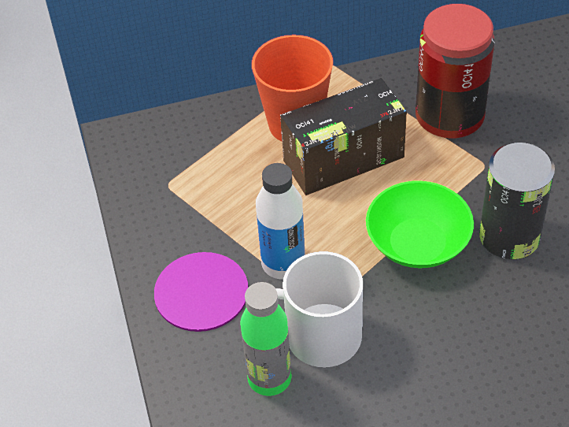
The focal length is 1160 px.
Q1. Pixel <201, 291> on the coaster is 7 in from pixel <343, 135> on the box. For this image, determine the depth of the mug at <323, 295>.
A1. approx. 37 in

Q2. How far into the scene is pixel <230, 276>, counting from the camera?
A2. approx. 38 in

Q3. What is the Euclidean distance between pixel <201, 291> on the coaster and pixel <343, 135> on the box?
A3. 7 in

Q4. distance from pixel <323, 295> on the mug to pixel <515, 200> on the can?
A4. approx. 7 in

